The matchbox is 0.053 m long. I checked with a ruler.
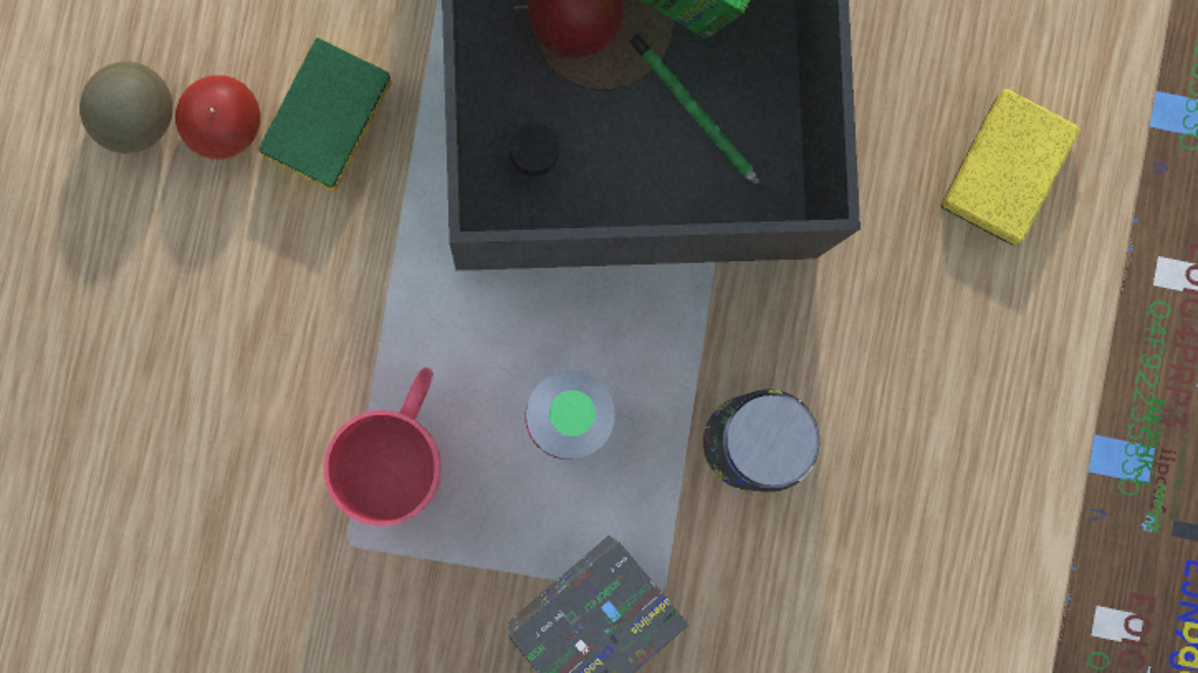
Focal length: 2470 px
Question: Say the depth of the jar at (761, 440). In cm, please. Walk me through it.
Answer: Real size ≈ 6.6 cm
Opposite edges: (757, 491), (765, 390)
Apparent size = √((765 − 757)² + (491 − 390)²) = 101 px
Depth = focal length × real size / apparent size = 2470 × 6.6 / 101 = 161.4 cm
